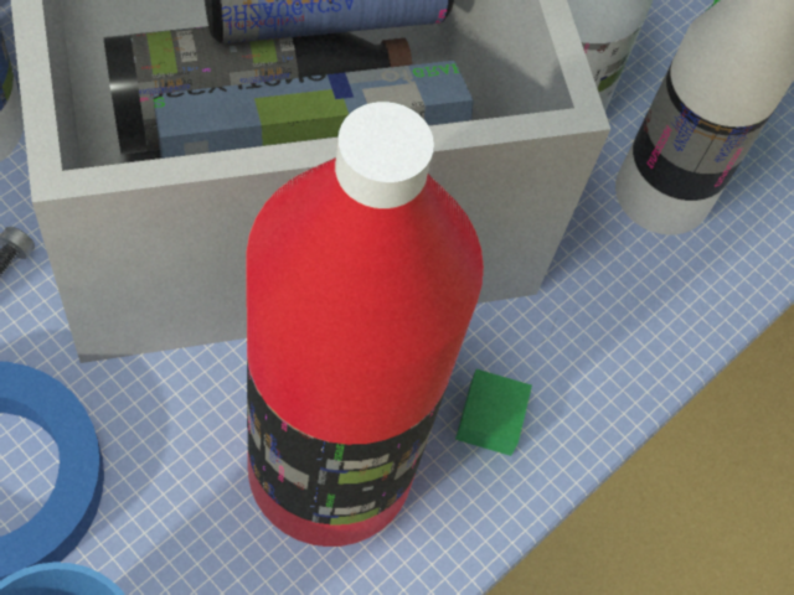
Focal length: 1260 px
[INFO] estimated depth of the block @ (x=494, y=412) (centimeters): 67.4
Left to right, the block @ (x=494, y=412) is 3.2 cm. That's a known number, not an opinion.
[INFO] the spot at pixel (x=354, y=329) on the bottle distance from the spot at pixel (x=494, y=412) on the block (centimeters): 24.9
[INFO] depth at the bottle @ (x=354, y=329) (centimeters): 43
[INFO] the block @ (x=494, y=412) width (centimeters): 3.2
